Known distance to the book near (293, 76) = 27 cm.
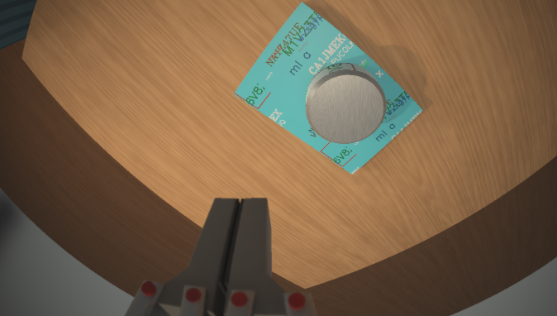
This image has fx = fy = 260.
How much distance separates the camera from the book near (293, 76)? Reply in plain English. The book near (293, 76) has a depth from the camera of 27 cm.
